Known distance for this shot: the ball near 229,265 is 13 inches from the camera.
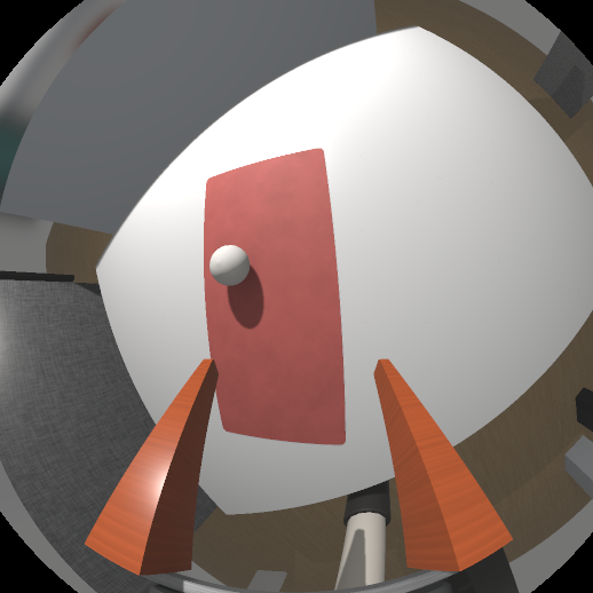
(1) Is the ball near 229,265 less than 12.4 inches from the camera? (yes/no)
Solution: No
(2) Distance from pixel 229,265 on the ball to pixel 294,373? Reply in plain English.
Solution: 7.9 inches
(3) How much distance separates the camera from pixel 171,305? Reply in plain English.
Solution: Depth: 17.4 inches.
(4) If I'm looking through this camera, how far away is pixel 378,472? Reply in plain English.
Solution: 12.6 inches from the camera.
